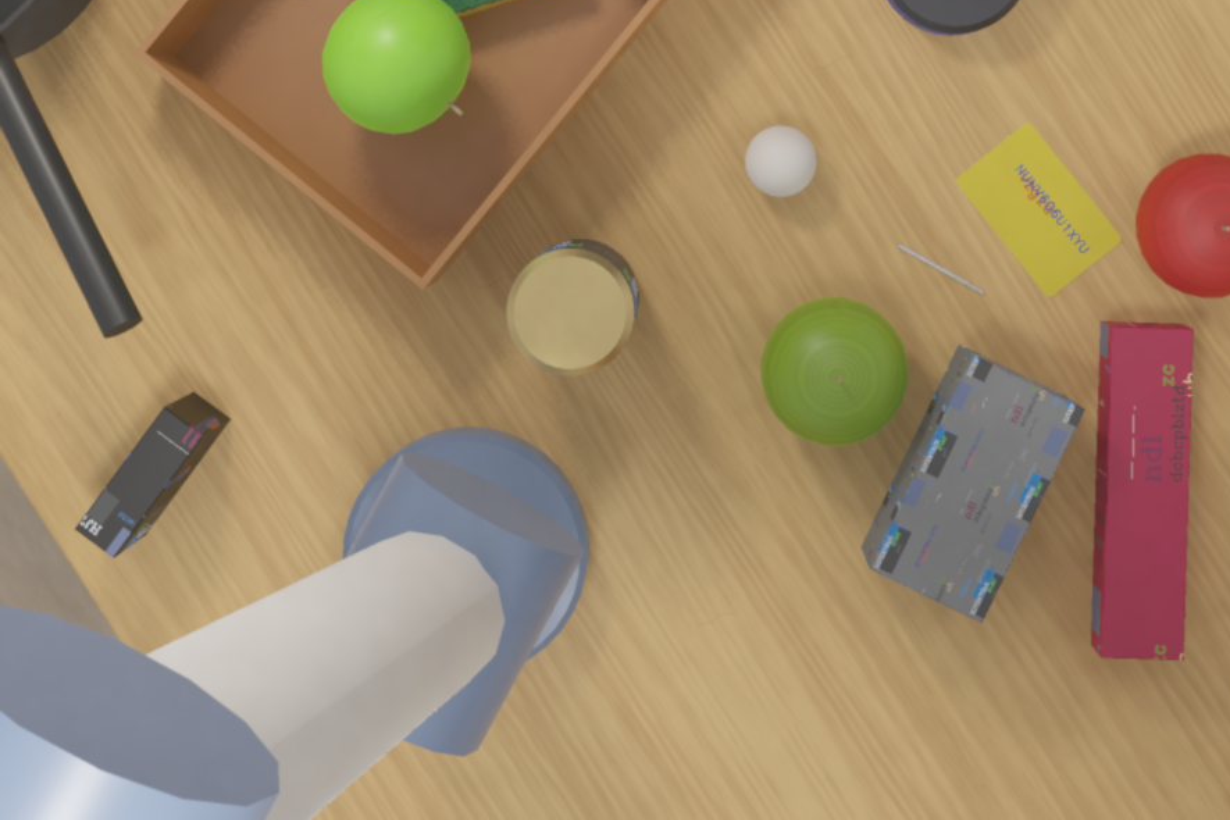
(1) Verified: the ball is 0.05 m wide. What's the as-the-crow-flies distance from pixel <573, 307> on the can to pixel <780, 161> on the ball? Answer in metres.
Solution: 0.2 m.
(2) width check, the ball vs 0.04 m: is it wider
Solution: Yes.
